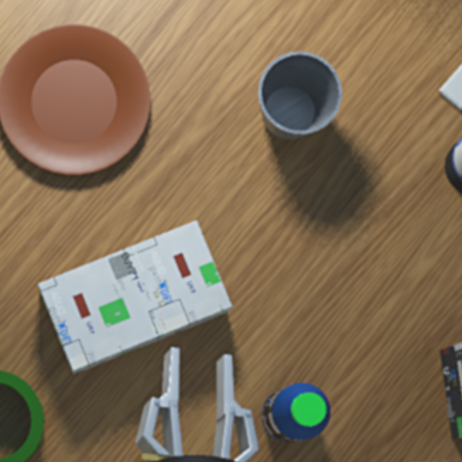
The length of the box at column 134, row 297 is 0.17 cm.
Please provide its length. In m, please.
Roughly 0.17 m. The 0.17 cm figure must have the wrong number or unit.
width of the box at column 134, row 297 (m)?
I'd put it at 0.09 m.
